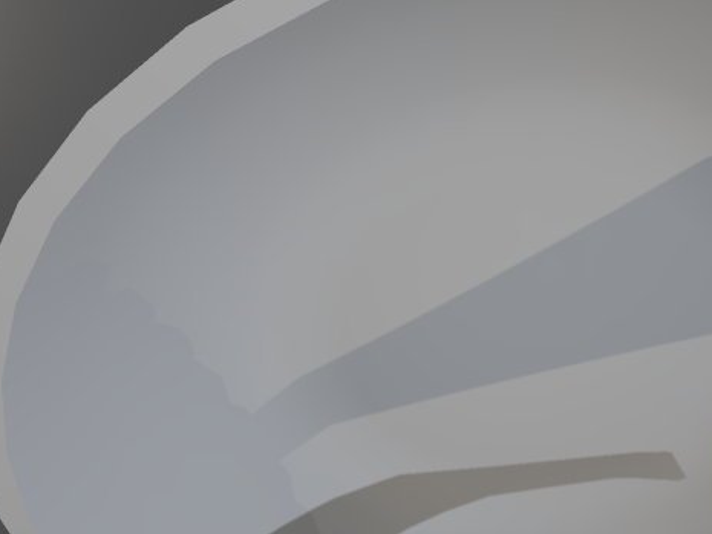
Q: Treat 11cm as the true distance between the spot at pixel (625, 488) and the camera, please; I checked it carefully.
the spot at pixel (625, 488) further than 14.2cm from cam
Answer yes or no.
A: no
